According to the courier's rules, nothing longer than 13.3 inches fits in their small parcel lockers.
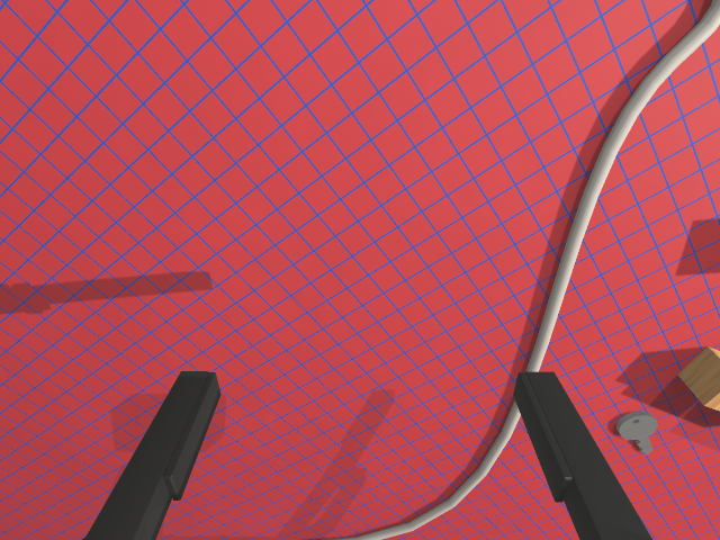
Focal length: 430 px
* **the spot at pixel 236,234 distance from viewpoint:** 8.2 inches.
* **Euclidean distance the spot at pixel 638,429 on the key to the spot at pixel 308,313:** 8.7 inches.
